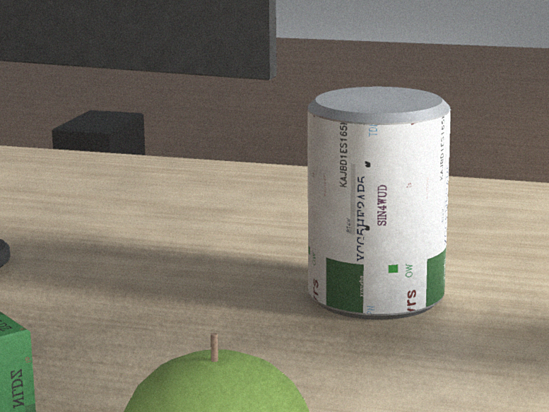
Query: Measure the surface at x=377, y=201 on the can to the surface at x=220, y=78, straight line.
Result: 380.6 cm
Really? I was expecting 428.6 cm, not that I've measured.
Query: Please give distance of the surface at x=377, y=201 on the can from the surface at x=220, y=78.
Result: 380.6 cm
